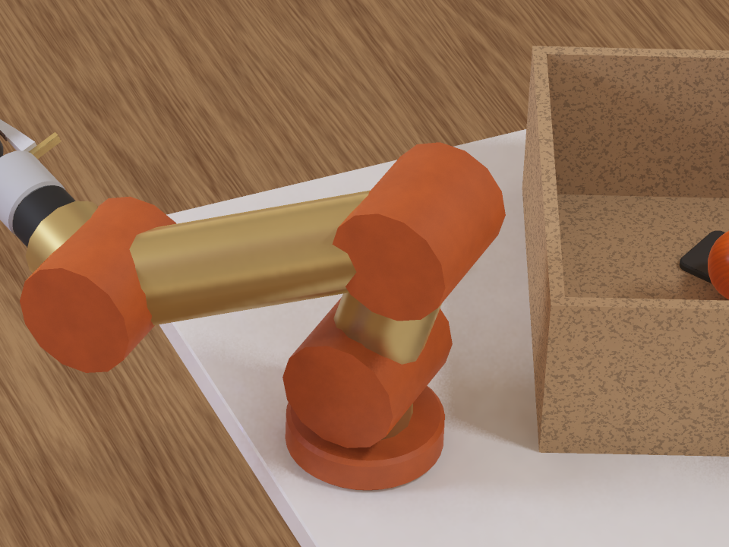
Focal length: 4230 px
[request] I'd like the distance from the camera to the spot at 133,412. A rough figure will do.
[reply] 4.9 m
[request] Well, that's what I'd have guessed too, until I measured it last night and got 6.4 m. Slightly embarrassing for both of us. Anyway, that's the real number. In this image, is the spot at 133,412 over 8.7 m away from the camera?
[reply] no
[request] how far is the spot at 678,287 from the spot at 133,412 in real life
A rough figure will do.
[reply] 1.3 m
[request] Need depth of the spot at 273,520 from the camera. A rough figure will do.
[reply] 6.2 m
